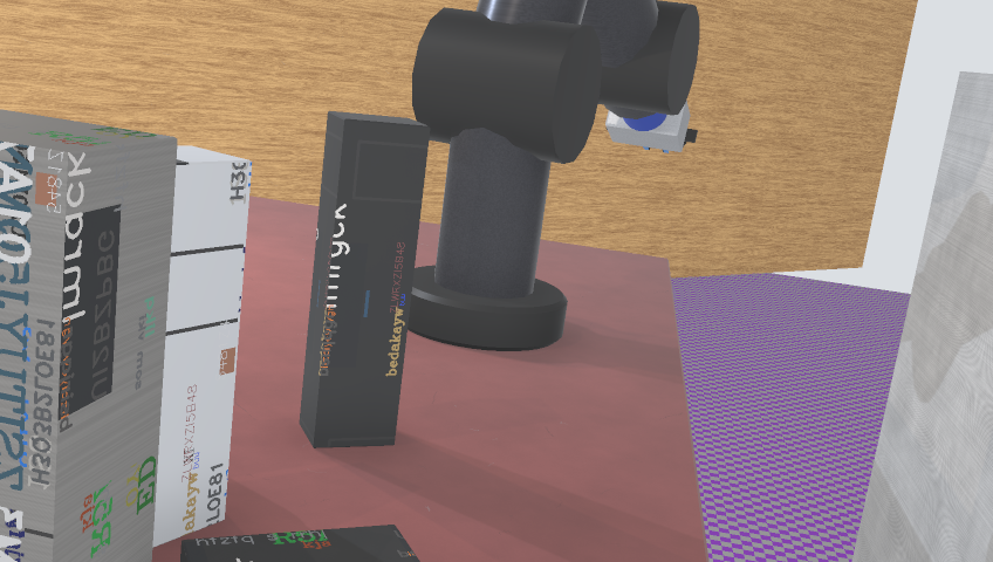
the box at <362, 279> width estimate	5.4 centimetres
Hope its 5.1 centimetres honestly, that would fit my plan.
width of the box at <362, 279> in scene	5.4 centimetres
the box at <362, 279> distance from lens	59.1 centimetres
